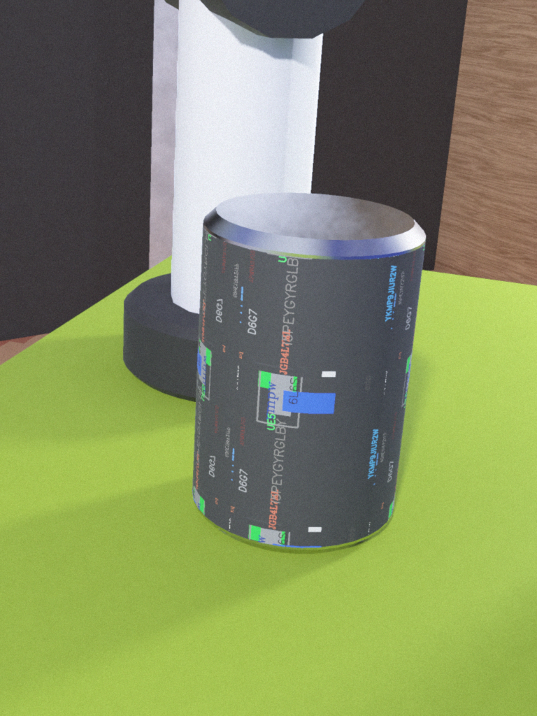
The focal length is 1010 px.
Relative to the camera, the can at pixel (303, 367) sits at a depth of 12.5 inches.
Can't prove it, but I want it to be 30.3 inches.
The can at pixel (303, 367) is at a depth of 12.5 inches.
